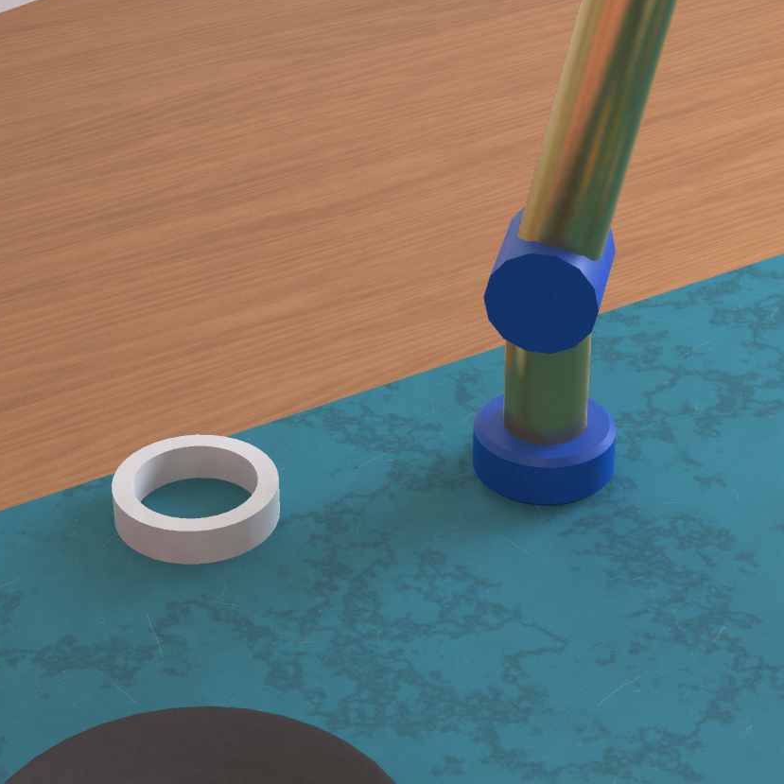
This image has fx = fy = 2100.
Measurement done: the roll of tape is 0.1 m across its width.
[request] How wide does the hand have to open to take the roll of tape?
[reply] The answer is 0.1 m.
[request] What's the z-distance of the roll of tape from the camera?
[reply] 1.2 m.
